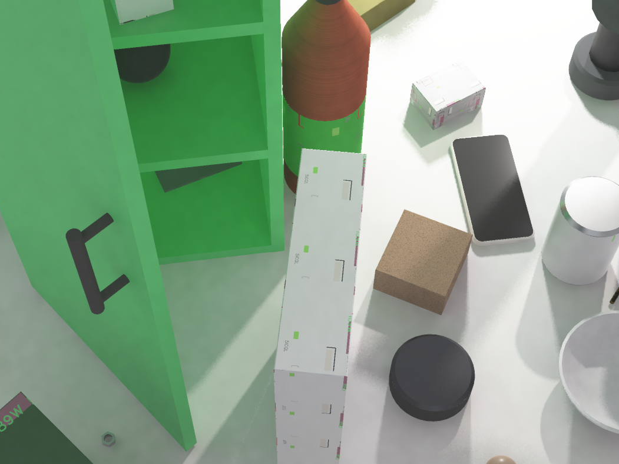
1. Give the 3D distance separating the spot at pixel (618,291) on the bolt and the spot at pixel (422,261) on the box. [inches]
9
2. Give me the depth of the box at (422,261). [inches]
47
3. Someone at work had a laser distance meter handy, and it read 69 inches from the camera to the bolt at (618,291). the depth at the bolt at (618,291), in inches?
69
